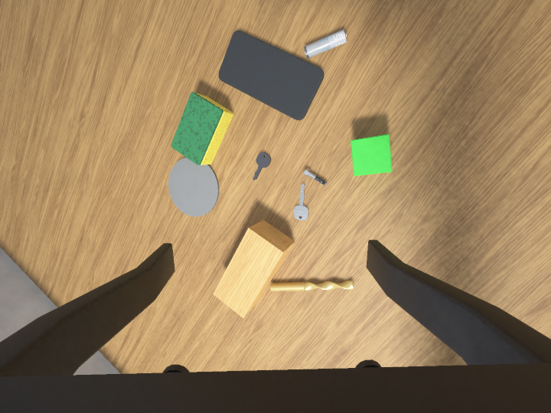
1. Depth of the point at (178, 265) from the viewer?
It's about 504 millimetres away.
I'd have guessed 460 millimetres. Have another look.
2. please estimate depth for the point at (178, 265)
Looks like 504 millimetres.
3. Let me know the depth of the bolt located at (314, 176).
That's 381 millimetres.
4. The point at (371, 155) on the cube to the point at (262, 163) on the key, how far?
I get 155 millimetres.
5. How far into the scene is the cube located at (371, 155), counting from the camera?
I'd say 319 millimetres.
